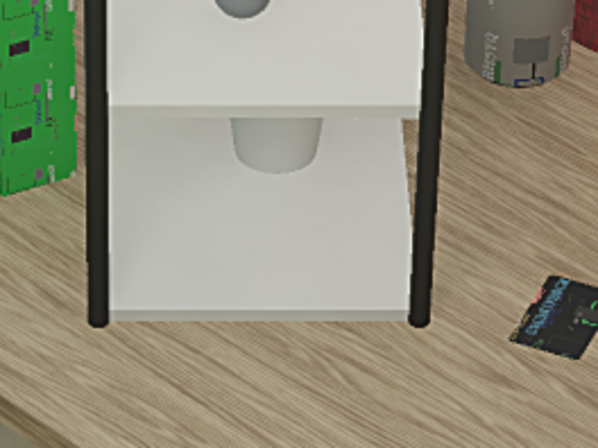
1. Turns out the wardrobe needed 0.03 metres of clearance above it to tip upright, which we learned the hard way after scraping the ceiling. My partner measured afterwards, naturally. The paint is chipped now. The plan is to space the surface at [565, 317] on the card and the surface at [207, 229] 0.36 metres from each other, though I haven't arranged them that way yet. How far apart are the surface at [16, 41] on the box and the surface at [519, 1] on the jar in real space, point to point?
about 0.4 metres
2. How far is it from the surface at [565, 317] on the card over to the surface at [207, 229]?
about 0.27 metres
